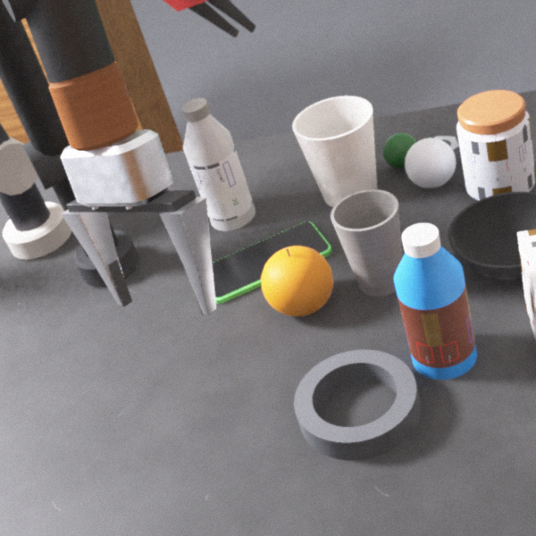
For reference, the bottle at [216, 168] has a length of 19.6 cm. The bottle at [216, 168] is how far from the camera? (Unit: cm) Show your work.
Physical size = 19.6 cm (from the question)
Opposite edges: (193, 99), (235, 228)
Size in the image = sqrt((235 - 193)^2 + (228 - 99)^2) = 136 px
Focal length ≈ 900 px
Depth = focal length * physical size / size in the image = 900 * 19.6 / 136 = 129.7 cm
